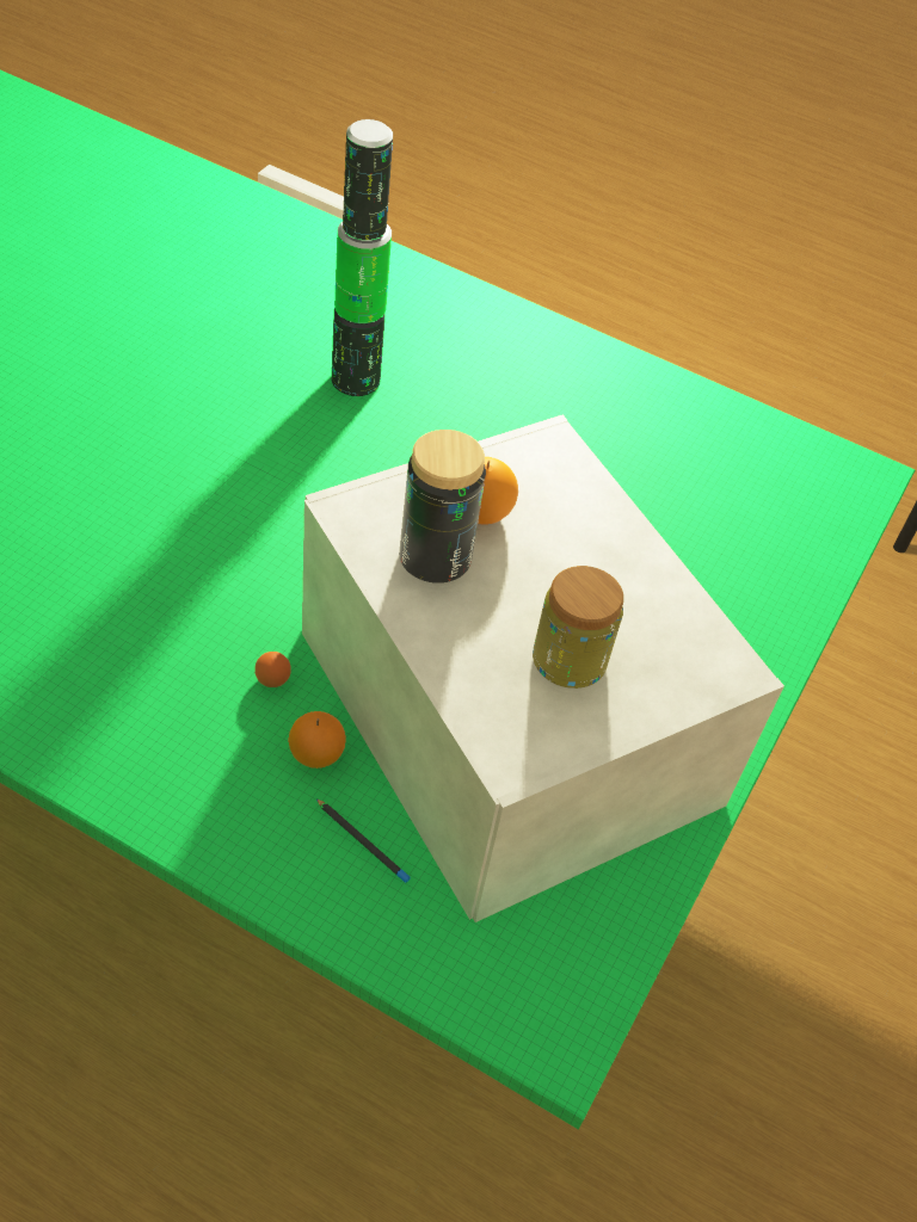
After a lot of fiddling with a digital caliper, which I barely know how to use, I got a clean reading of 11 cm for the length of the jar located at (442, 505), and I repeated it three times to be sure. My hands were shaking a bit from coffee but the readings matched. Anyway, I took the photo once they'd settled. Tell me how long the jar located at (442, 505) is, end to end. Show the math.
Actual size: about 11.0 cm (given)
No estimate is needed, so the answer is 11.0 cm.
